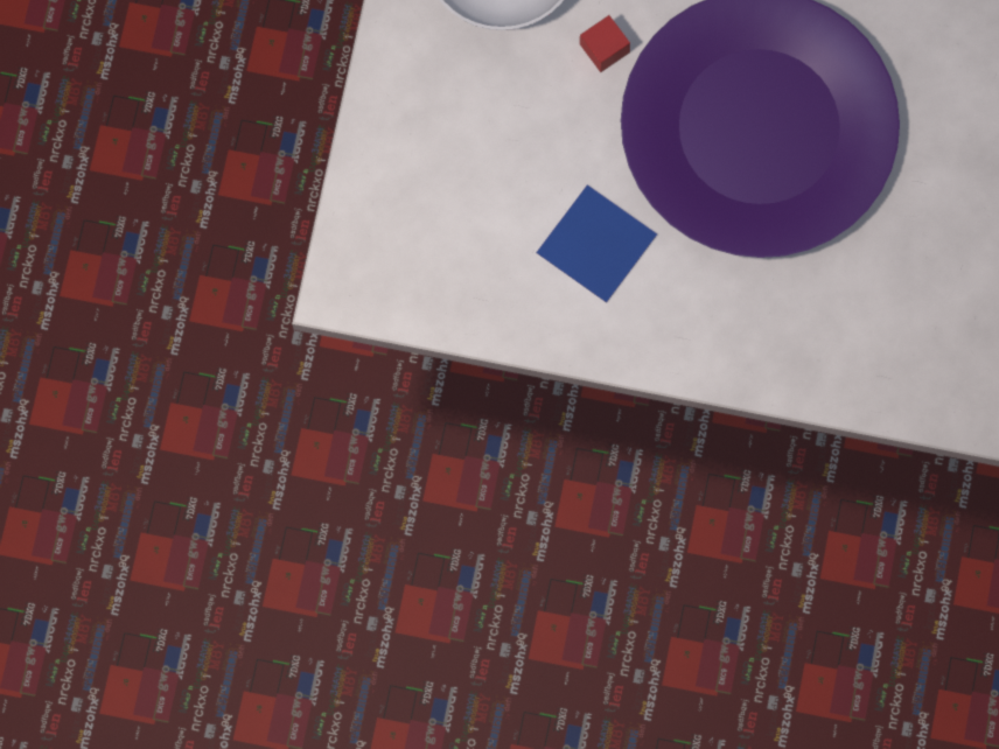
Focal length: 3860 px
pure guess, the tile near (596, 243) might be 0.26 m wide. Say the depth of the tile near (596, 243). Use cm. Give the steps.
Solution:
Physical size: about 8.2 cm
Edges: (561, 218), (631, 268)
Size in pixels = sqrt((631 - 561)^2 + (268 - 218)^2) = 86 px
Depth = focal length * physical size / size in pixels = 3860 * 8.2 / 86 = 368.0 cm
